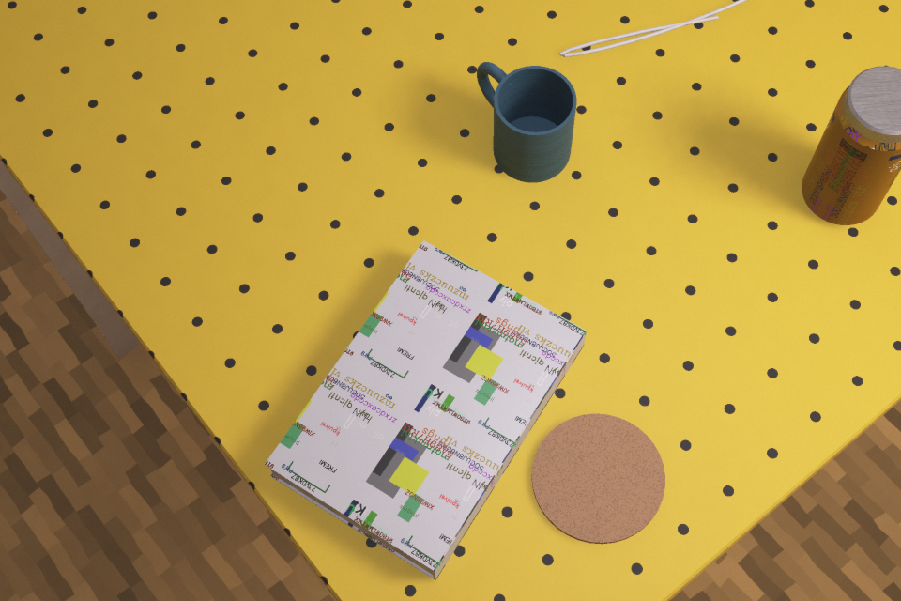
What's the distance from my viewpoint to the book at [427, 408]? Depth: 95.8 cm.
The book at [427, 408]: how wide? About 15.5 cm.
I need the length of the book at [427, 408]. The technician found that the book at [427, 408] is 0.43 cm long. I think there's been a mix-up: it looks like 22.3 cm, not 0.43 cm.
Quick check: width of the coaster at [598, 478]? Looks like 10.1 cm.
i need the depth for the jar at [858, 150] Depth: 94.6 cm.
